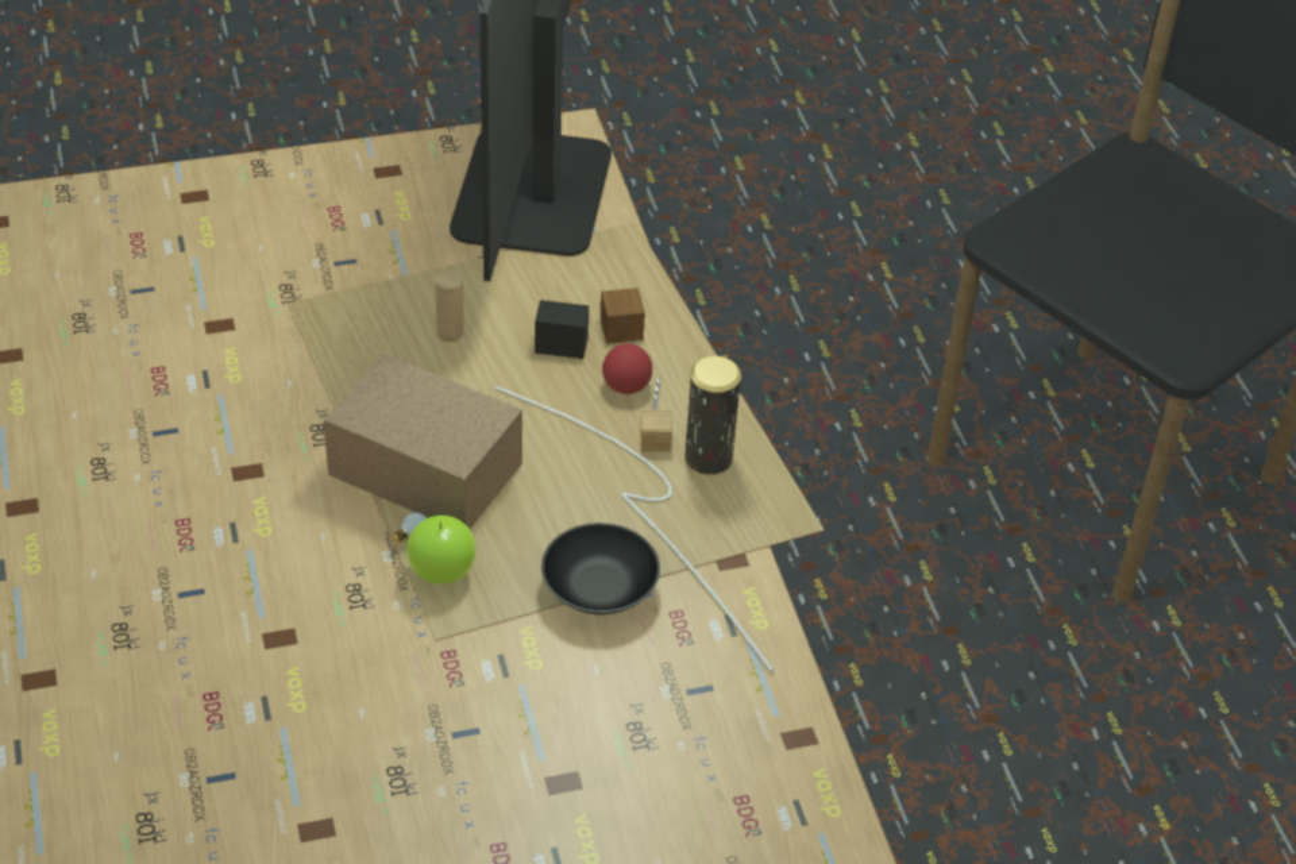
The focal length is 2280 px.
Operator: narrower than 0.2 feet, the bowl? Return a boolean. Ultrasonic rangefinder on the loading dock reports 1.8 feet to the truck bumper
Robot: false
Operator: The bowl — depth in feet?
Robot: around 7.7 feet
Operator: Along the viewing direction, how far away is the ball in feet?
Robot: around 8.2 feet
